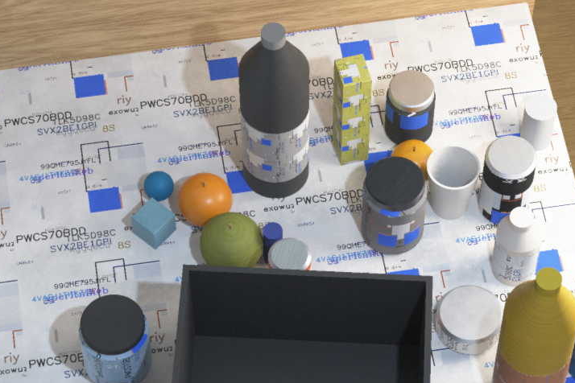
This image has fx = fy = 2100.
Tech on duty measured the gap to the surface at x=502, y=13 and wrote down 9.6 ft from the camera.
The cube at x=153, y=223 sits 8.9 ft from the camera.
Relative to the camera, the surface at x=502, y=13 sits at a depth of 9.6 ft.
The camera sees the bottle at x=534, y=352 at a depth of 7.9 ft.
